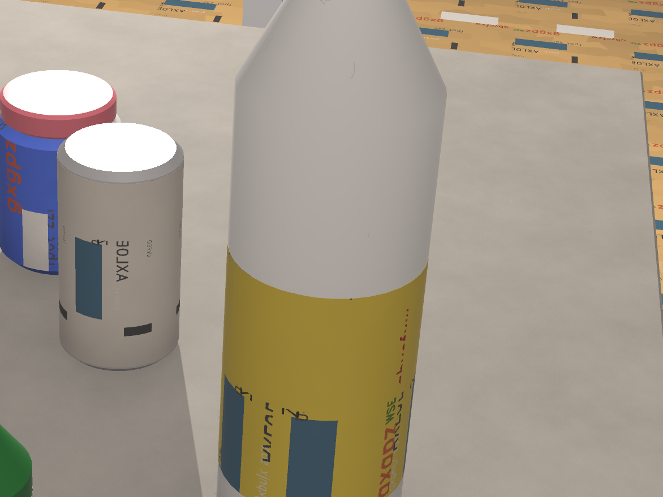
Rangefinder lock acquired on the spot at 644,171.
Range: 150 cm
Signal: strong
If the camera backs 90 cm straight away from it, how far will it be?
240 cm.

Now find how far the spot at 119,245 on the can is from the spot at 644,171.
58 cm.

